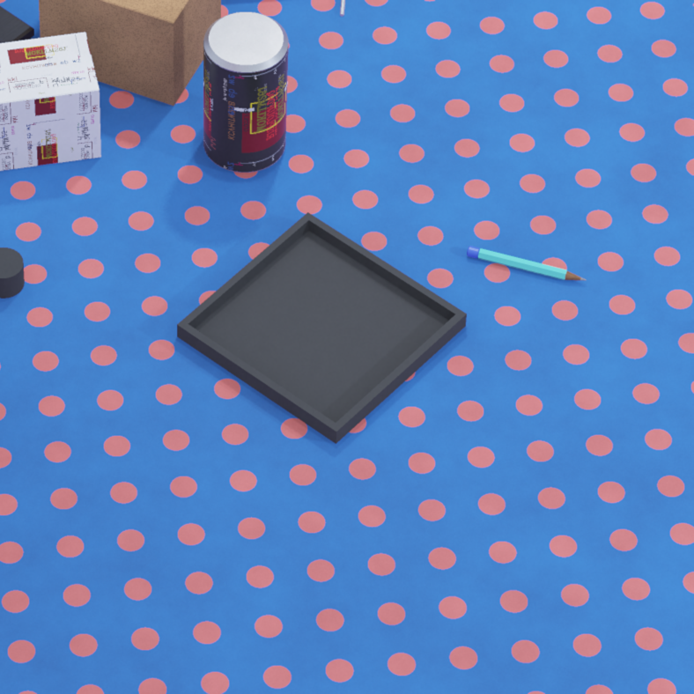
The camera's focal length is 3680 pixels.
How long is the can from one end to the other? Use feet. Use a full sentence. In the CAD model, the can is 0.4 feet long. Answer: Along its longest axis, the can measures 0.4 feet.
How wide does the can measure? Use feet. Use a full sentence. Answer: The true width of the can is 0.2 feet.
